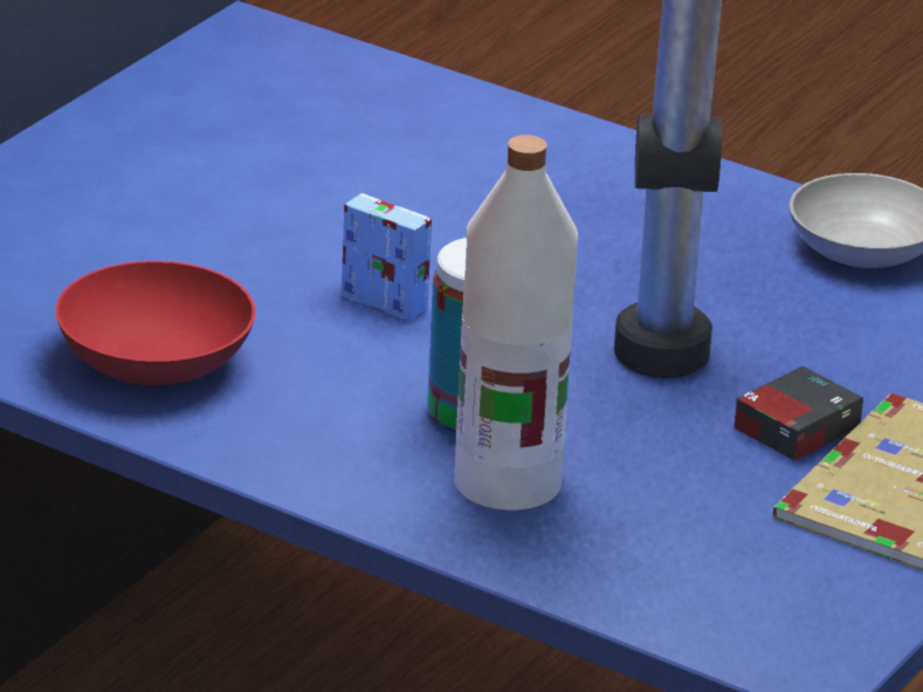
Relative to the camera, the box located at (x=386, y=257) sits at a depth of 3.58m.
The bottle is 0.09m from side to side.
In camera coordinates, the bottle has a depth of 3.4m.
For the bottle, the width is 0.09m.
